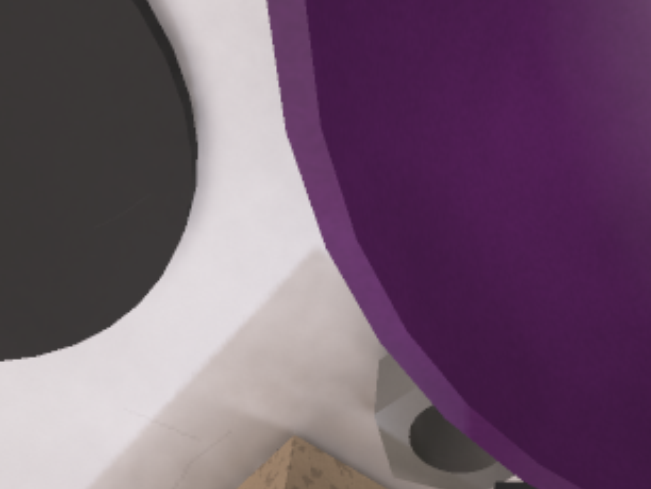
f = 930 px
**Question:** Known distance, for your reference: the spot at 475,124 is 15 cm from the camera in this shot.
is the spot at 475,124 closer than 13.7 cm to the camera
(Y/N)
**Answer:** N

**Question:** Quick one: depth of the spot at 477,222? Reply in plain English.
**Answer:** The depth is 14.9 cm.

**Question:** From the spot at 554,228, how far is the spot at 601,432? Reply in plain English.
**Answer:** I get 3.6 cm.

